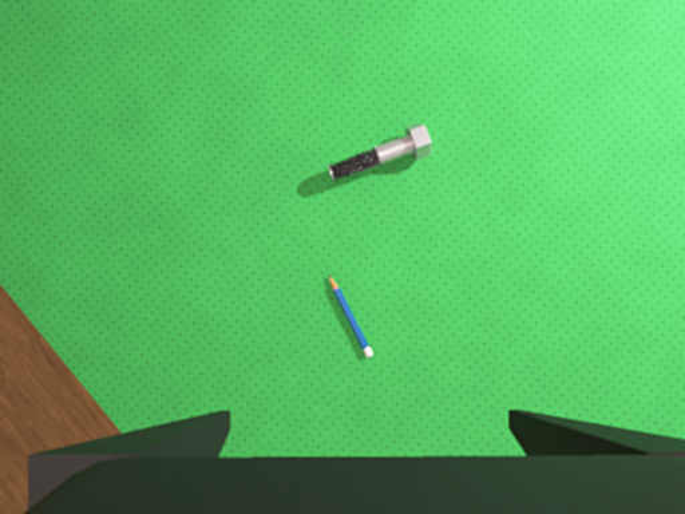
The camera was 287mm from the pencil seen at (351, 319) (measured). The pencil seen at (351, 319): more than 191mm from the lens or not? Yes.
